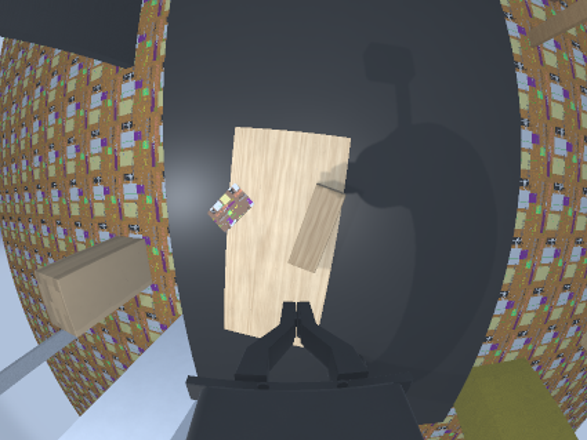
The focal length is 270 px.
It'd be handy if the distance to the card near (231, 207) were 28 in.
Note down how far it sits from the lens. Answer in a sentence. I'd estimate 20 in.
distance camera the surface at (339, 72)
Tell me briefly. Somewhere near 16 in.
